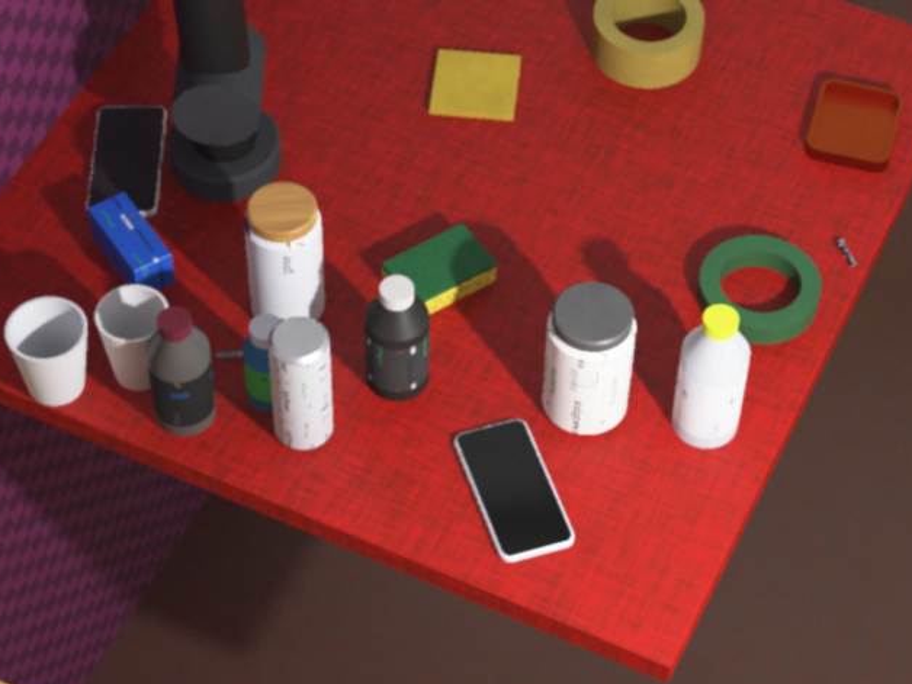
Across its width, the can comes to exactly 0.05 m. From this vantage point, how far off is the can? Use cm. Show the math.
Actual span ≈ 5.0 cm (your figure)
Edges: (271, 384), (329, 381)
Apparent span = √((329 - 271)² + (384 - 381)²) = 58 px
Focal length ≈ 2420 px
Distance from the camera = focal length × actual span / apparent span = 2420 × 5.0 / 58 = 208.6 cm
